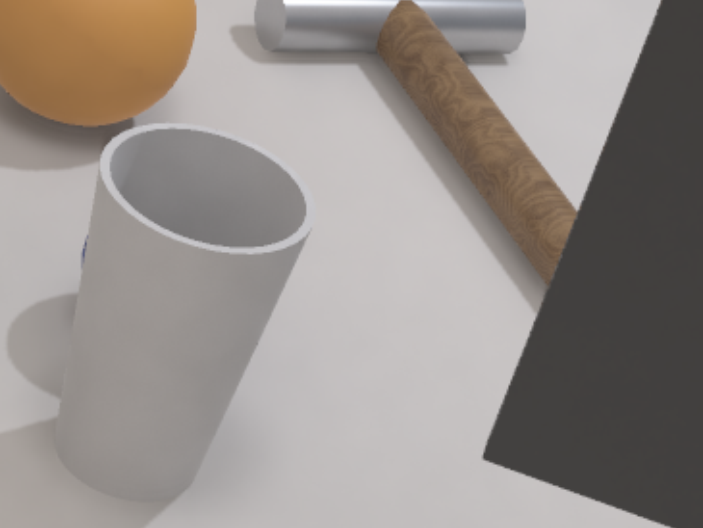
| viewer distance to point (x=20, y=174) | 108 cm |
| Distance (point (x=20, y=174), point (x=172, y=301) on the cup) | 20 cm |
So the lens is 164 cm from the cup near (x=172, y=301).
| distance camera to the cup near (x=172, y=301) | 164 cm |
